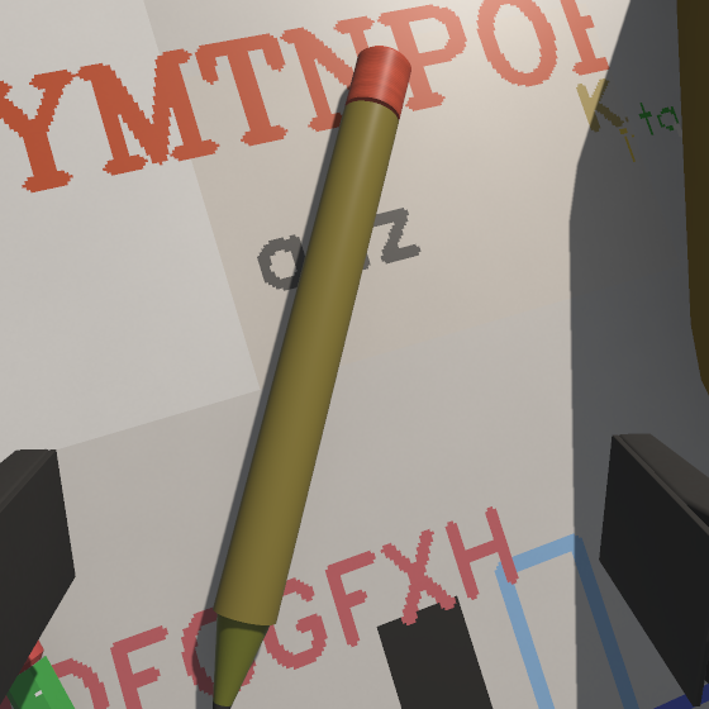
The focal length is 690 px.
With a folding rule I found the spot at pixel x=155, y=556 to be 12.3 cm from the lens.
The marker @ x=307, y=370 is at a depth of 12.2 cm.
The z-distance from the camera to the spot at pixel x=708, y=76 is 14.9 cm.
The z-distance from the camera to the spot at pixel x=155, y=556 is 12.3 cm.
